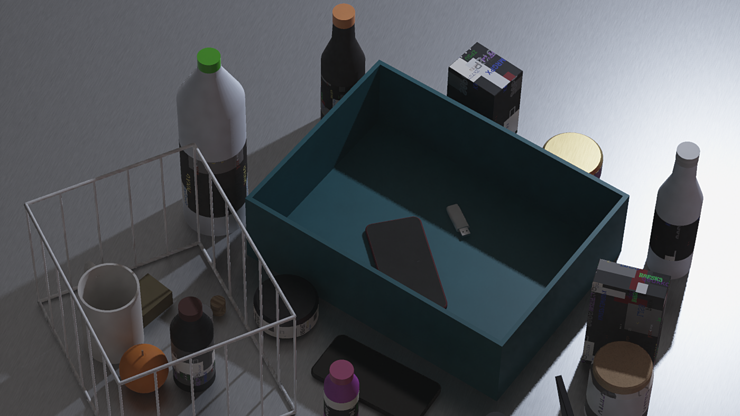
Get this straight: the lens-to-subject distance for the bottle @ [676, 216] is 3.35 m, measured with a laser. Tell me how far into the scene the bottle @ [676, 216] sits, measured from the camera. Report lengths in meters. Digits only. 3.35
